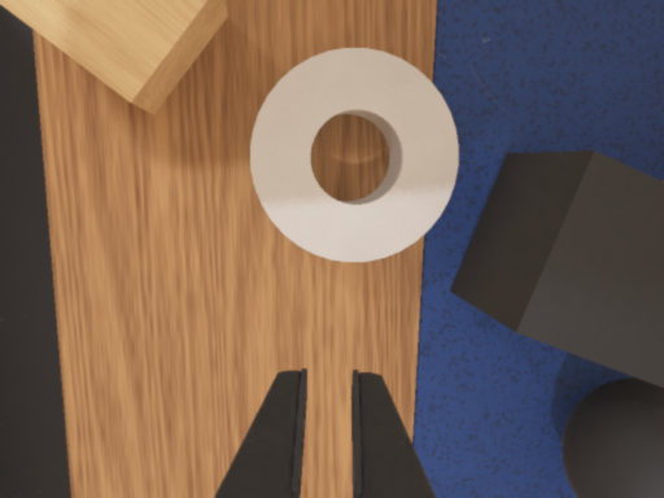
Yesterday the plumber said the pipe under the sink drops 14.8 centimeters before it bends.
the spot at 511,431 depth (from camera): 24.4 centimeters
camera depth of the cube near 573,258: 17.3 centimeters
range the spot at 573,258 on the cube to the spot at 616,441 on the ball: 7.5 centimeters
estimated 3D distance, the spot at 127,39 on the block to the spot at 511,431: 20.5 centimeters
